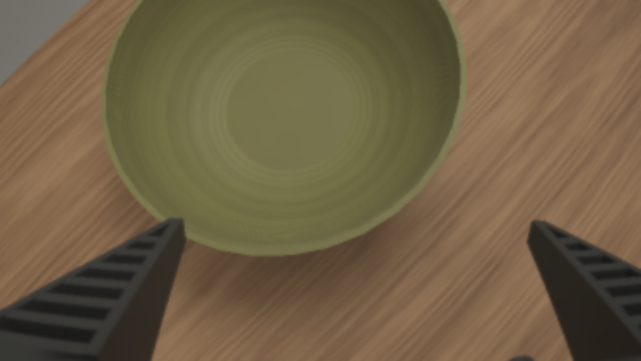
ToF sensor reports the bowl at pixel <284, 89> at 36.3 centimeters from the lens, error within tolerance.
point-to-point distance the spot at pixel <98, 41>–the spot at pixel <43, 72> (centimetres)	5.9
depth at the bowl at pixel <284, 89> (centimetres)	36.3
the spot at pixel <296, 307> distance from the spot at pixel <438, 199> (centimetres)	12
